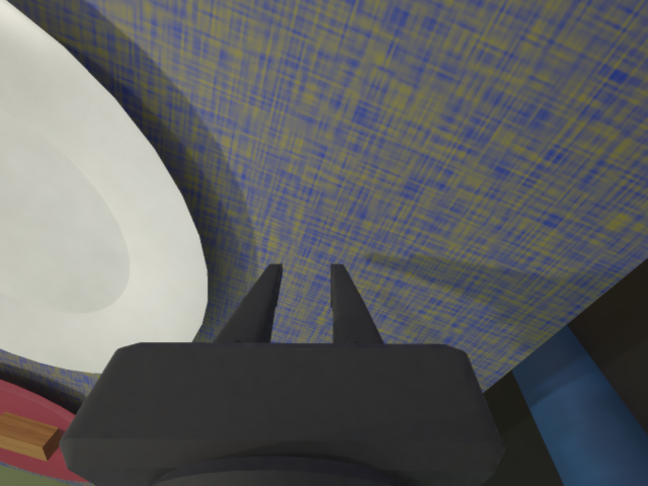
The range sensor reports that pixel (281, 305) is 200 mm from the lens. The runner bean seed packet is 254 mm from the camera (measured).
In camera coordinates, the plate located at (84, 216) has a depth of 176 mm.
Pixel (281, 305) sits 200 mm from the camera.
